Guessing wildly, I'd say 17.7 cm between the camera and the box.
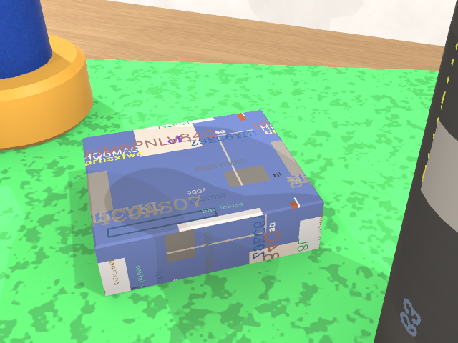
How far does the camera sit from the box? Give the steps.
Actual span ≈ 8.6 cm
Edges: (91, 217), (302, 171)
Span in the image = sqrt((302 - 91)^2 + (217 - 171)^2) = 216 px
Focal length ≈ 520 px
Distance from the camera = focal length * actual span / span in the image = 520 * 8.6 / 216 = 20.7 cm
